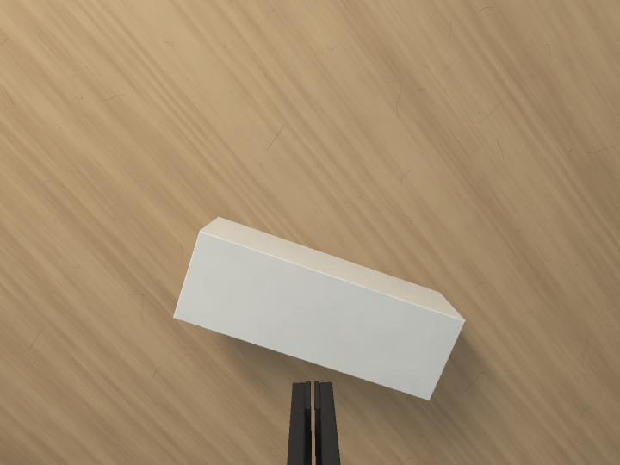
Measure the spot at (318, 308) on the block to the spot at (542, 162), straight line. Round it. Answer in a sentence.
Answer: Measured in 3D, the distance from the spot at (318, 308) on the block to the spot at (542, 162) is 16 centimeters.
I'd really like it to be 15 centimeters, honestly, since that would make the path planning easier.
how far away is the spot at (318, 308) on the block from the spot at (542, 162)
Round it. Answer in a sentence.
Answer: The distance from the spot at (318, 308) on the block to the spot at (542, 162) is 16 centimeters.
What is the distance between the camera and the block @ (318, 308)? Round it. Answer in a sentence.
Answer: The camera sees the block @ (318, 308) at a depth of 22 centimeters.
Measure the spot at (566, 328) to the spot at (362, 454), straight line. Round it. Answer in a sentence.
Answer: The distance from the spot at (566, 328) to the spot at (362, 454) is 16 centimeters.
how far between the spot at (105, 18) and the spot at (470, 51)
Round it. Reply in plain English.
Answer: Straight-line distance, the spot at (105, 18) to the spot at (470, 51): 21 centimeters.
